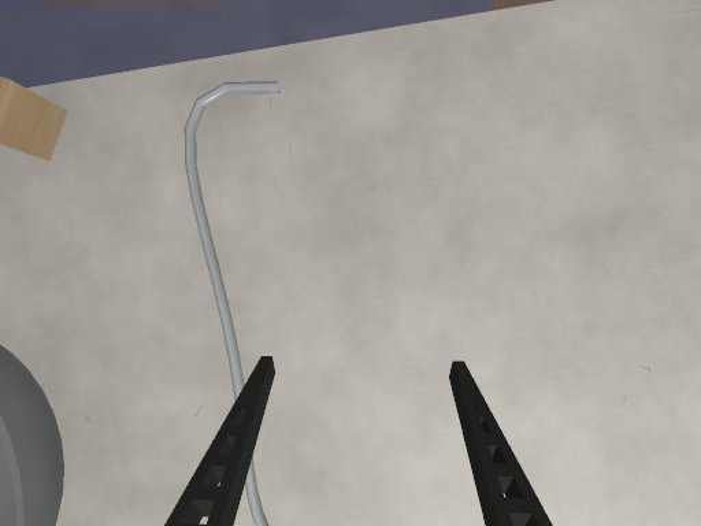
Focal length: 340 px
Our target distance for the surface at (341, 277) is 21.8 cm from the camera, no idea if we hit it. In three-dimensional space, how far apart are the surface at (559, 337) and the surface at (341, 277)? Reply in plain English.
From the surface at (559, 337) to the surface at (341, 277) it is 11.2 cm.

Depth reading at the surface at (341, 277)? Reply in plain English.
The camera sees the surface at (341, 277) at a depth of 17.3 cm.

